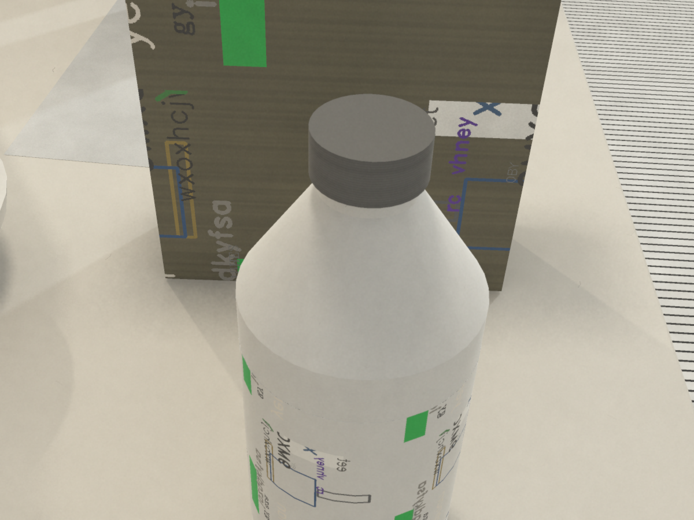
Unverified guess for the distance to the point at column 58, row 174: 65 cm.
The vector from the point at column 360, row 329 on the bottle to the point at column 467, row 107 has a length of 16.1 cm.
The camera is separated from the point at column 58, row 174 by 46.6 cm.
